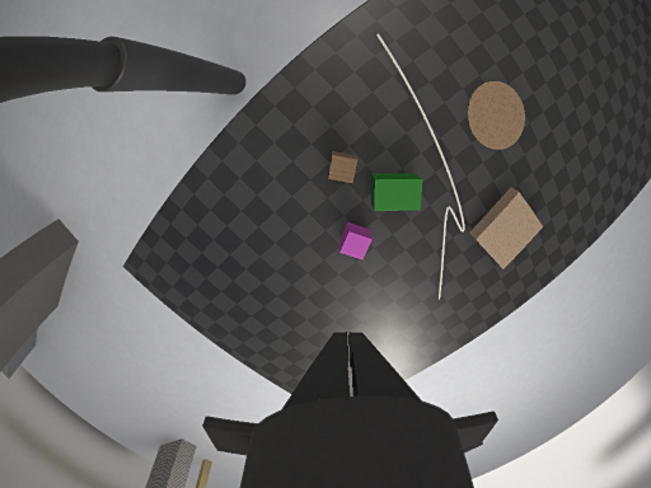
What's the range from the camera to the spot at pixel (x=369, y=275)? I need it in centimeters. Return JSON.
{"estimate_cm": 46.1}
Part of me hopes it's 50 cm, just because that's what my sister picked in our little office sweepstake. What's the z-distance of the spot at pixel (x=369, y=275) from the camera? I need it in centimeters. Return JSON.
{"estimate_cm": 46.1}
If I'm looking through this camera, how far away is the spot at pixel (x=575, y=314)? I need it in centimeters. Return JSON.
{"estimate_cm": 137}
